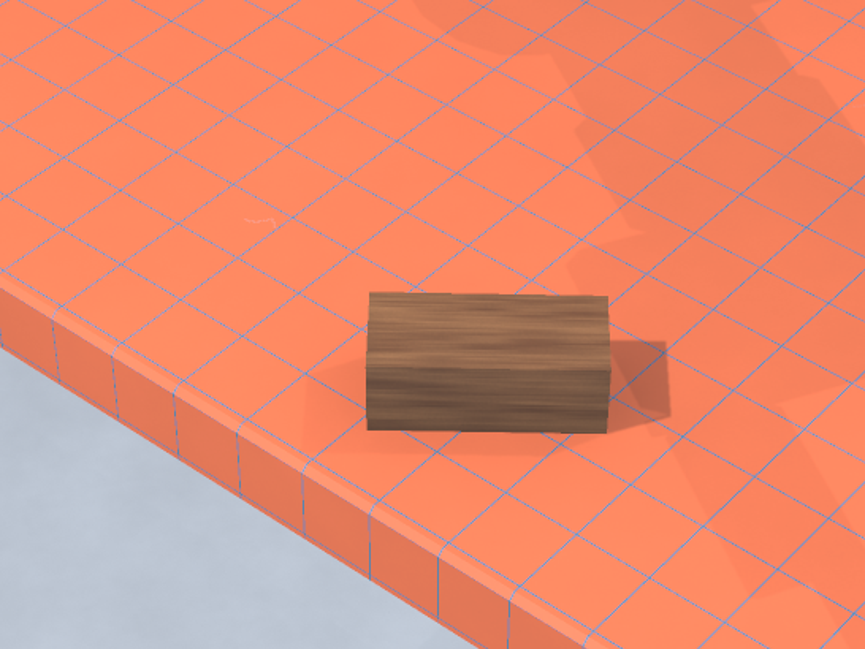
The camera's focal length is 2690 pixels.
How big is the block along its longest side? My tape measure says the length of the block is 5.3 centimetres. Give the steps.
Physical size = 5.3 cm (as stated)
Answer: 5.3 cm
